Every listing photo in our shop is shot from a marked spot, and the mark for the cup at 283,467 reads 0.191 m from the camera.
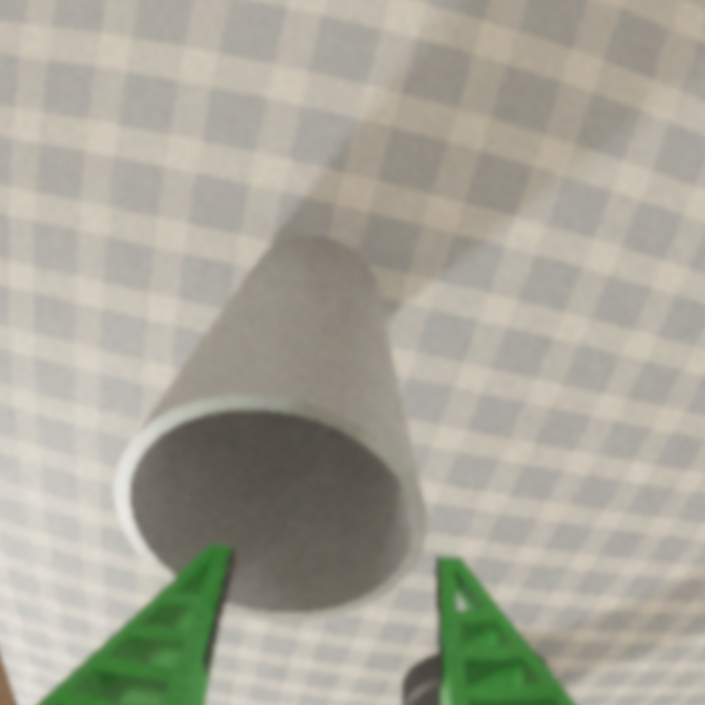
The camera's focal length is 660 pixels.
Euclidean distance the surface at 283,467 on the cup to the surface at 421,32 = 0.136 m.
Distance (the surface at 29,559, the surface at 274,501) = 0.211 m.
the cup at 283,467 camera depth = 0.191 m.
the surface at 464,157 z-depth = 0.202 m.
